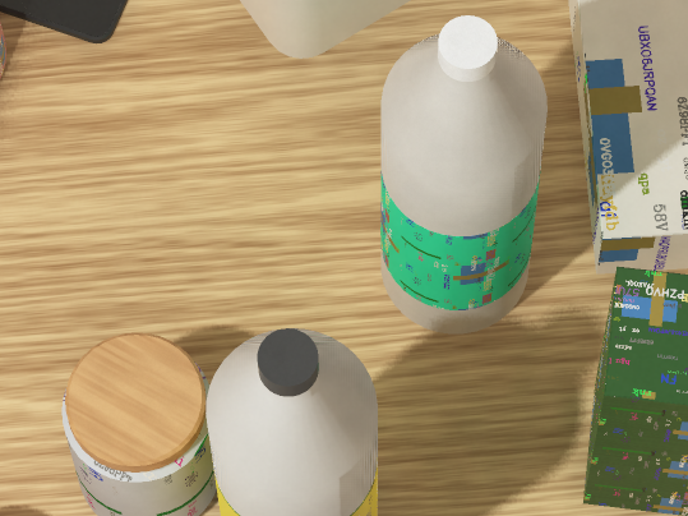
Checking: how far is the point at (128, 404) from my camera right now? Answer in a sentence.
The camera depth at the point at (128, 404) is 1.79 meters.
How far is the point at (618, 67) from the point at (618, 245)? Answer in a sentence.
A straight line from the point at (618, 67) to the point at (618, 245) would be 0.11 meters long.
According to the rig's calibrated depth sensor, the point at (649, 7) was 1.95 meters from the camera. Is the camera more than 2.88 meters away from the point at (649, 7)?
no
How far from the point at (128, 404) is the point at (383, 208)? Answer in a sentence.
A string stretched from the point at (383, 208) to the point at (128, 404) would measure 0.18 meters.
